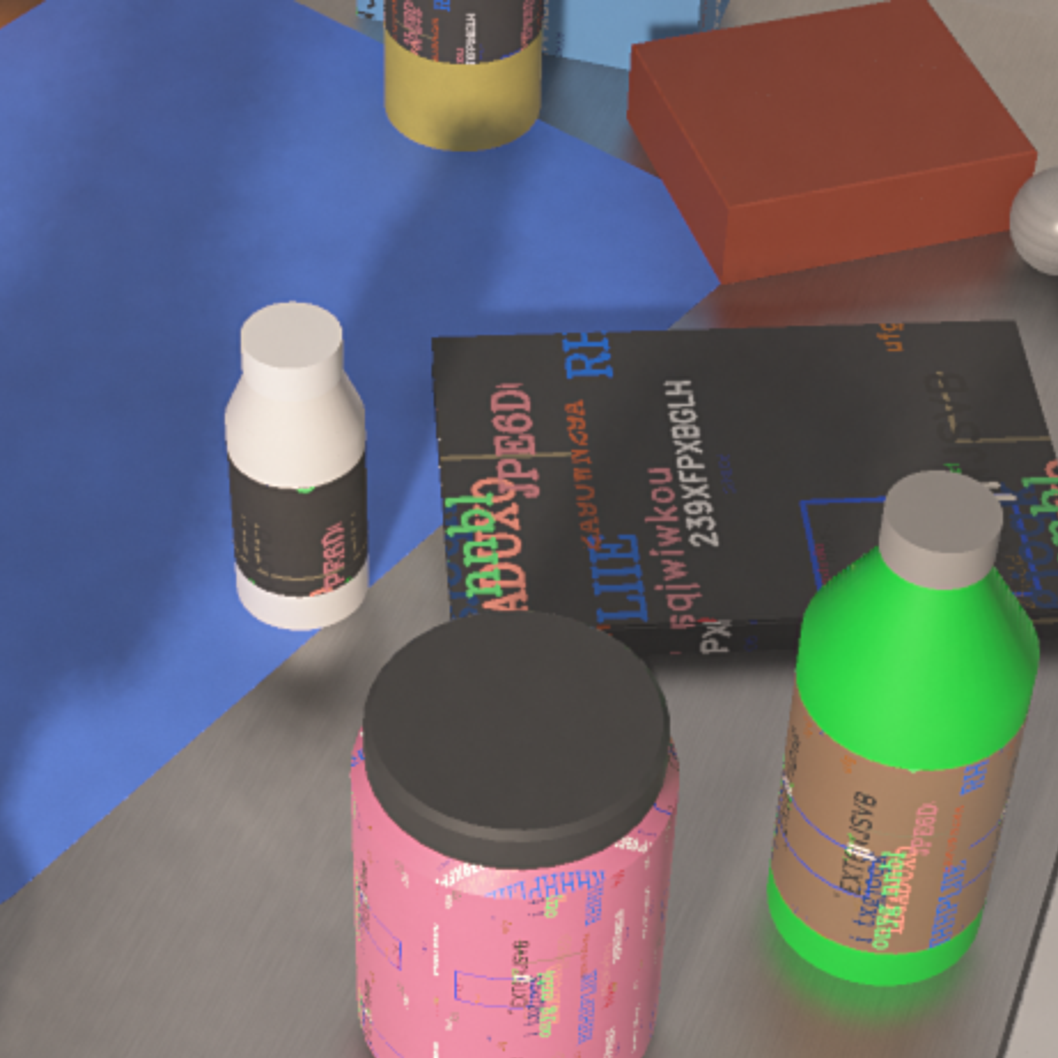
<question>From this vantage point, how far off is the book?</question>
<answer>Close to 93.6 cm.</answer>
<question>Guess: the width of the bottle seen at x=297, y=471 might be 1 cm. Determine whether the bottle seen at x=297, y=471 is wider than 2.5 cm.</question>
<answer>yes</answer>
